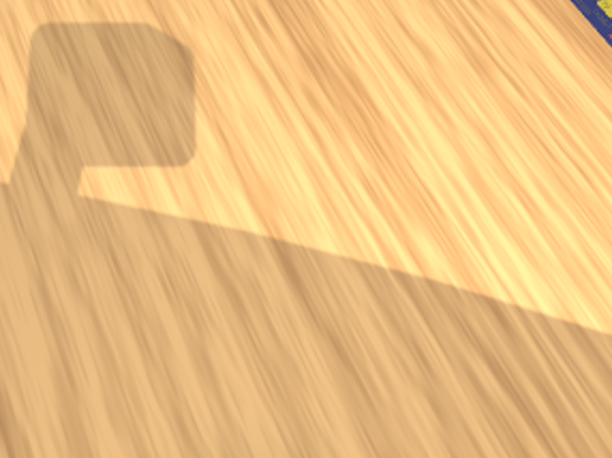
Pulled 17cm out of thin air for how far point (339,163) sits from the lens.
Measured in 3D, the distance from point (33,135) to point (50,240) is 5.3cm.
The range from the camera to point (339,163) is 27.3cm.
